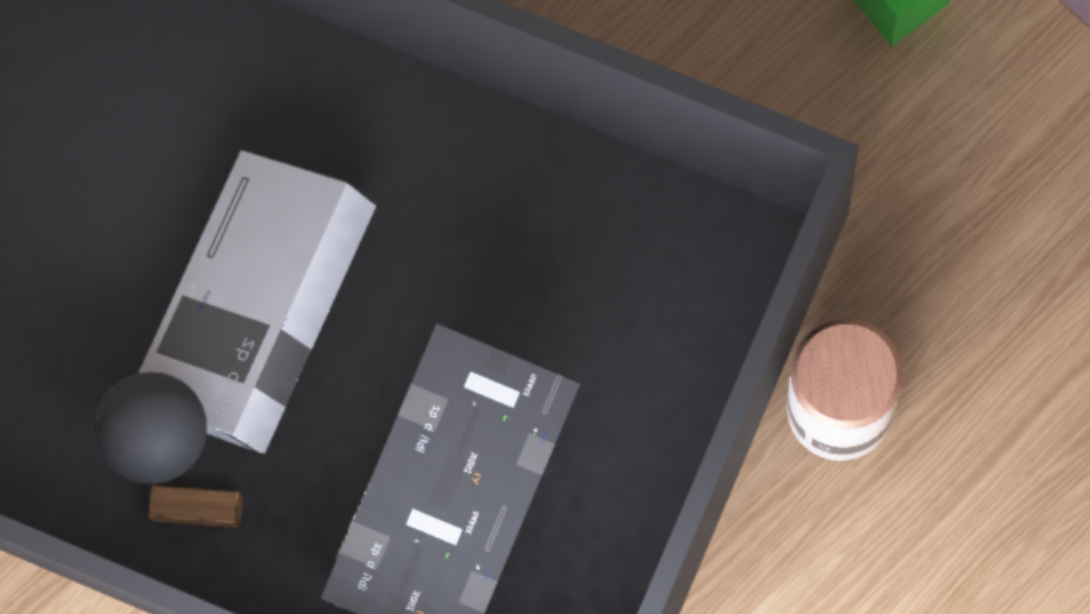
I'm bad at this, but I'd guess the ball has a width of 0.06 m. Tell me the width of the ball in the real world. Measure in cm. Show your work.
Distance ≈ 196.3 cm
Edges: (111, 466), (189, 388)
Apparent size = √((189 - 111)² + (466 - 388)²) = 110 px
Focal length ≈ 3320 px
Physical size = distance · apparent size / focal length = 196.3 · 110 / 3320 = 6.5 cm
